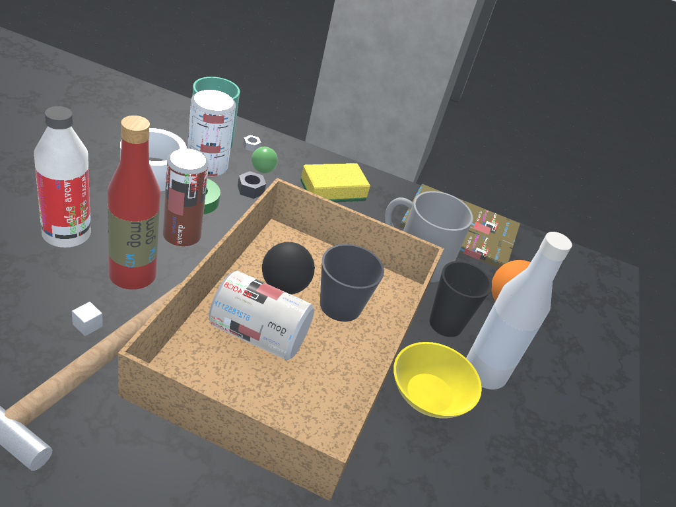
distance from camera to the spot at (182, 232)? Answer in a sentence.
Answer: That's 0.939 m.
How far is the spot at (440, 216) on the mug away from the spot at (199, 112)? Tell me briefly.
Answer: roughly 0.388 m
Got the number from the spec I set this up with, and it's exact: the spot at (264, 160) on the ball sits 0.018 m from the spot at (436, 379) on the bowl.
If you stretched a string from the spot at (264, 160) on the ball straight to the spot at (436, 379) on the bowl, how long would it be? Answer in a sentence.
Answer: I think there's been a mix-up: it looks like 0.45 m, not 0.018 m.
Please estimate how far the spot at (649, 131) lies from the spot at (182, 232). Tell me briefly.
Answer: Roughly 2.752 m in a straight line.
